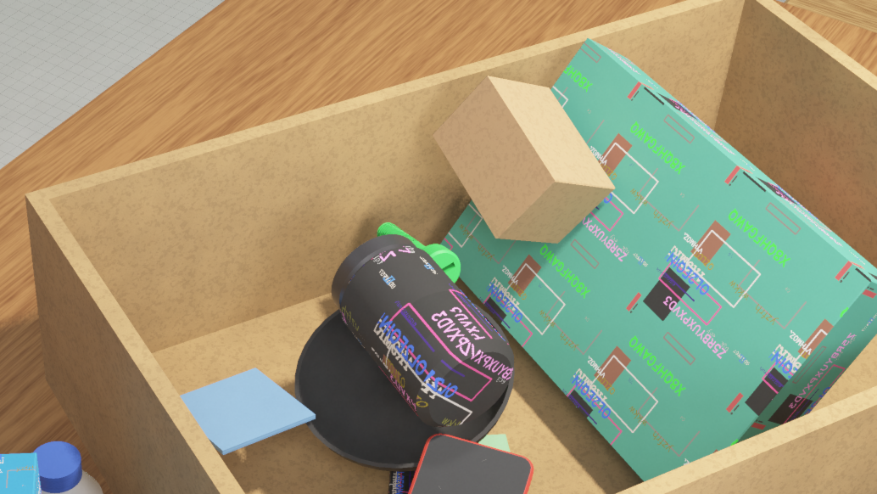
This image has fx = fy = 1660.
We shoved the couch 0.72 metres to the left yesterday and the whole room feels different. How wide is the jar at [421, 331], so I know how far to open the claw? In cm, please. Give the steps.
Depth ≈ 105.7 cm
Endpoints: (377, 363), (464, 295)
Span in the image = √((464 - 377)² + (363 - 295)²) = 110 px
True span = depth · span in the image / focal length = 105.7 · 110 / 1660 = 7.0 cm
